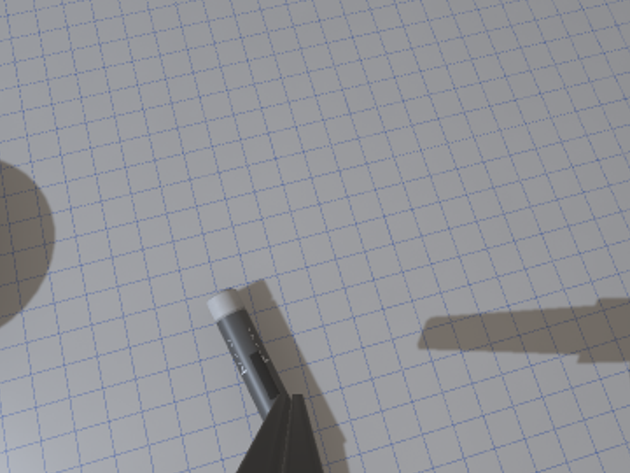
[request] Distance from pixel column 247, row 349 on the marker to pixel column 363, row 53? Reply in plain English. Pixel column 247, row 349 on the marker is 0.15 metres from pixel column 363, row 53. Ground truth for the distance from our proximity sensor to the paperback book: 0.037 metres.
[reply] From what you told me, 0.15 metres.
